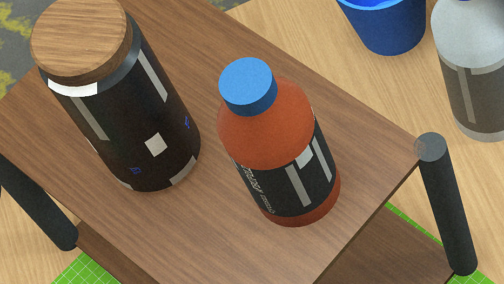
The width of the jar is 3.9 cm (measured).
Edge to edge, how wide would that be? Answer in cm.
3.9

